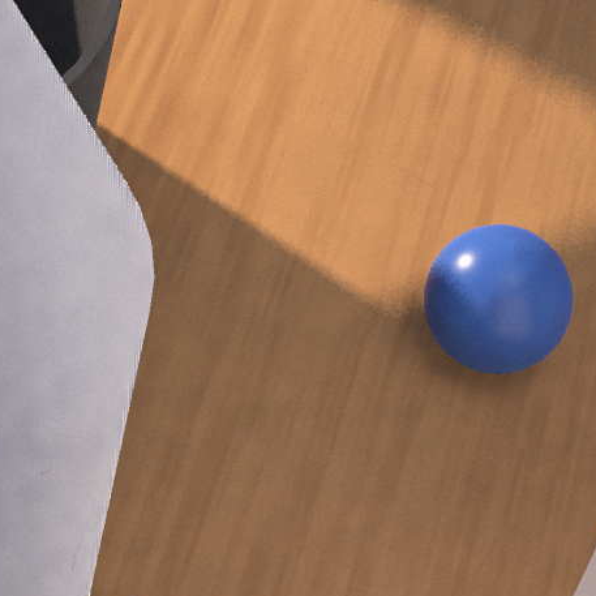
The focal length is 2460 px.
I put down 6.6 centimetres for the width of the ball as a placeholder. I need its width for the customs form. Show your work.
Depth ~ 69.2 cm
Endpoints: (424, 299), (571, 299)
Span in pixels = 571 - 424 = 147 px
Physical span = depth * span in pixels / focal length = 69.2 * 147 / 2460 = 4.1 cm
